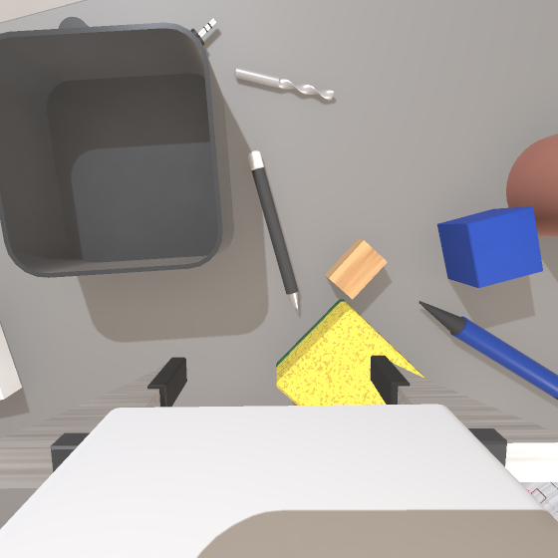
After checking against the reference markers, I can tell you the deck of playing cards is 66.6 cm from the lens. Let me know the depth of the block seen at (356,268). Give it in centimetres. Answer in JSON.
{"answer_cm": 23.5}

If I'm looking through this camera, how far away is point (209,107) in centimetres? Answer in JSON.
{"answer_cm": 18.2}

